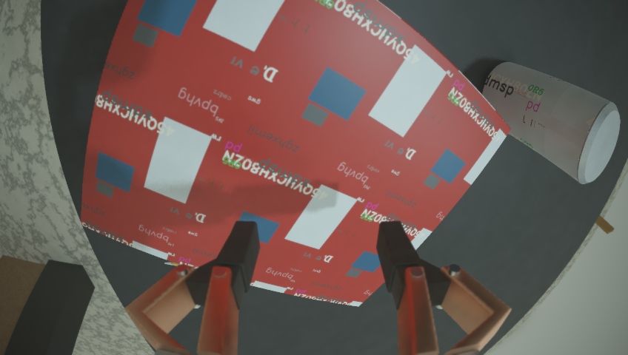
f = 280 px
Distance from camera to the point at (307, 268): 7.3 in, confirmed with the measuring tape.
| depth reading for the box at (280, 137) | 5.2 in. |
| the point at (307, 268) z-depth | 7.3 in. |
